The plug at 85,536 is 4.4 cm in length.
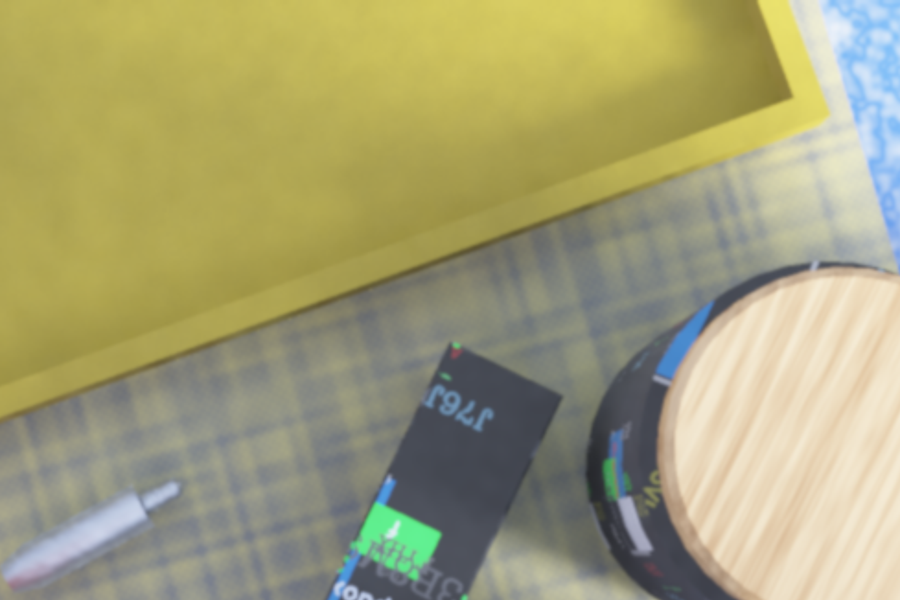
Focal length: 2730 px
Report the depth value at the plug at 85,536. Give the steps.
True size ≈ 4.4 cm, as given
Edges: (6, 580), (178, 485)
Size in the image = √((178 - 6)² + (580 - 485)²) = 196 px
Depth = focal length · true size / size in the image = 2730 · 4.4 / 196 = 61.3 cm
